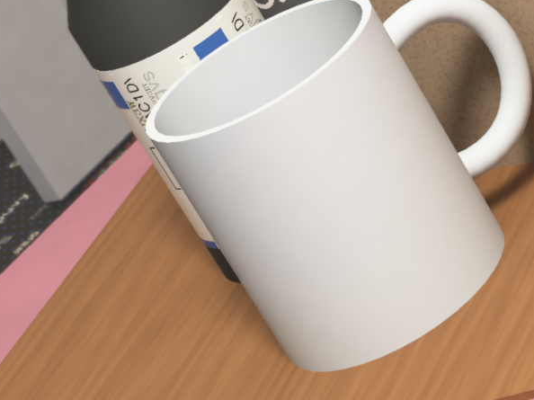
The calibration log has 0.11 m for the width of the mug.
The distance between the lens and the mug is 0.69 m.
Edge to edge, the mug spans 0.11 m.
